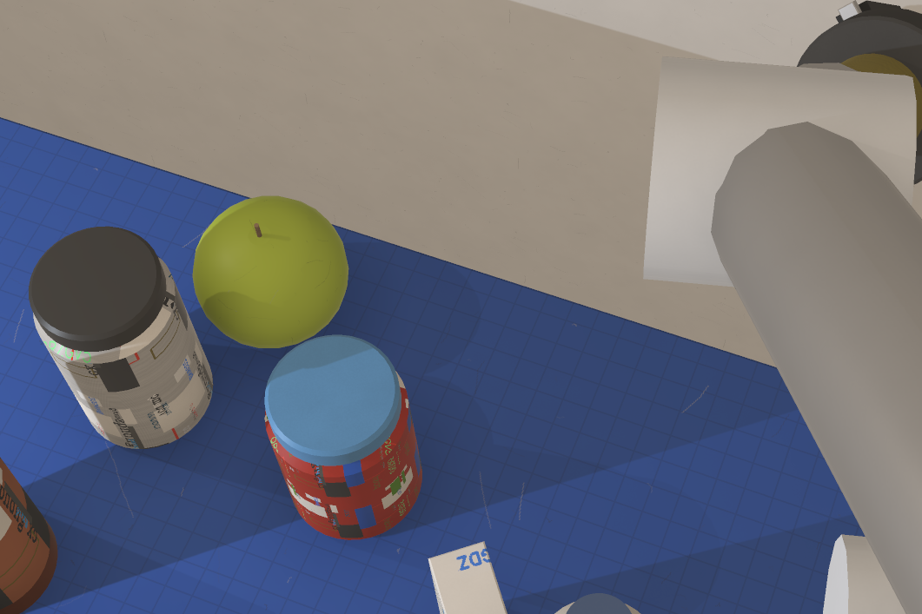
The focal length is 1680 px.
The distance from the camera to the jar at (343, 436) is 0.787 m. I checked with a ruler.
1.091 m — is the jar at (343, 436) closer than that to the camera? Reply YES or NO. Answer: YES
